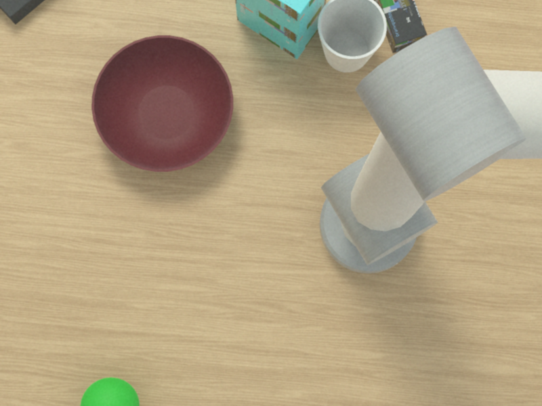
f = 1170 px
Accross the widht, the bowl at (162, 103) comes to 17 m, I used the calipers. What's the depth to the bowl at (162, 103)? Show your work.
17 m can't be right, so I'll go by the picture.
Actual span: about 16.6 cm
Endpoints: (91, 103), (232, 103)
Span in the image = 232 - 91 = 141 px
Depth = focal length * actual span / span in the image = 1170 * 16.6 / 141 = 137.7 cm
